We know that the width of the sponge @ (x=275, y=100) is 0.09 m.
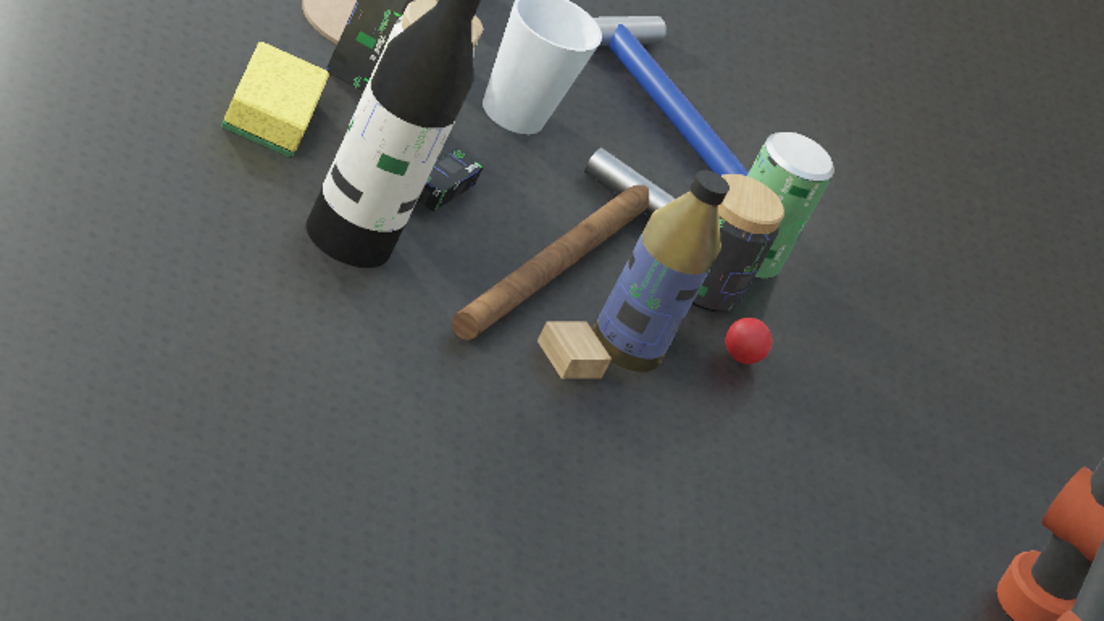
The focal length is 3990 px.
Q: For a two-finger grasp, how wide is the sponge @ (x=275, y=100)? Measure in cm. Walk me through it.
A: Real size = 9.0 cm (given)
So the width is 9.0 cm.
